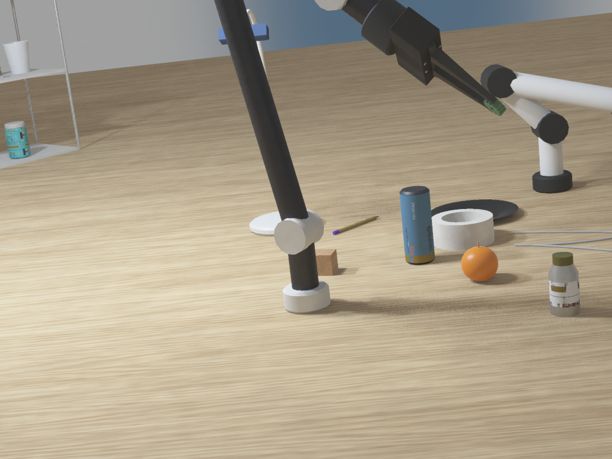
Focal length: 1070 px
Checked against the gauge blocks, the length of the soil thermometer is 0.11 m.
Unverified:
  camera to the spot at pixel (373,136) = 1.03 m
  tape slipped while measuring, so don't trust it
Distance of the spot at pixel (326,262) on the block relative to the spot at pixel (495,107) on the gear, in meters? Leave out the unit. 0.52
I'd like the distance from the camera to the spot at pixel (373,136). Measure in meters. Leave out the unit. 3.19
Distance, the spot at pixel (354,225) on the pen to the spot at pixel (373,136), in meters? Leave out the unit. 1.04
